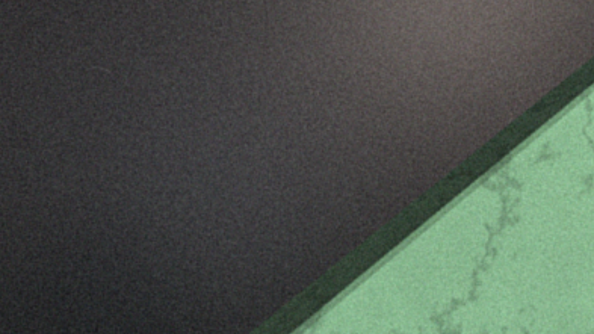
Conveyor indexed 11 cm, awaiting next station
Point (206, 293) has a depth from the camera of 87.4 cm.
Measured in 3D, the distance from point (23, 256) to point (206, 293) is 25.9 cm.
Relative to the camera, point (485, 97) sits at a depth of 98.7 cm.
